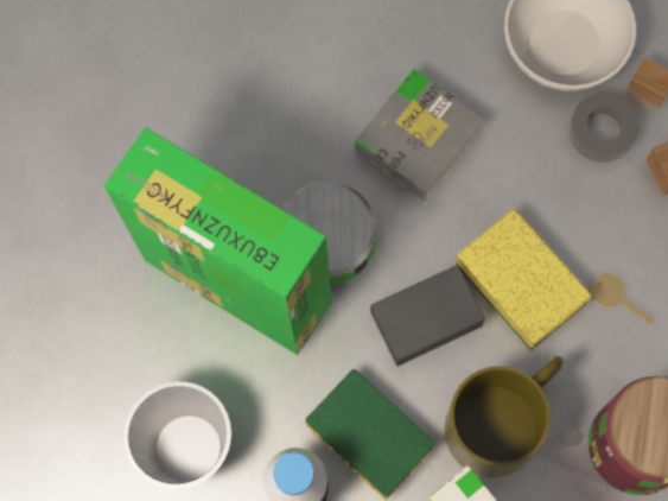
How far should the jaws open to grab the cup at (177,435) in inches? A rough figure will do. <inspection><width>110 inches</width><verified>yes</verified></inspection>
110 inches can't be right. It looks like about 3 inches.
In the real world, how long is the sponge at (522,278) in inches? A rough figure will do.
about 4 inches
